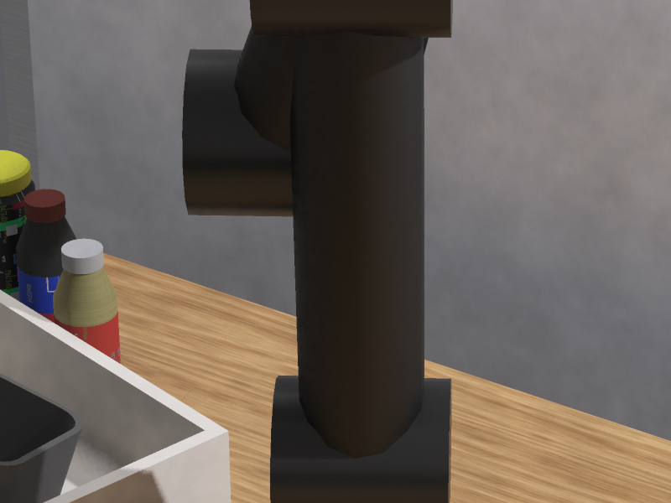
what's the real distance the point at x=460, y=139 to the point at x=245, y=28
0.21 m
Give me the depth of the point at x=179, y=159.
2.5 m
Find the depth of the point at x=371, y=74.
1.64 m
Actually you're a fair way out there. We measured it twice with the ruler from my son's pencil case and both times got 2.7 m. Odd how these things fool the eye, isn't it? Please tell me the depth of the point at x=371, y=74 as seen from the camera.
2.7 m
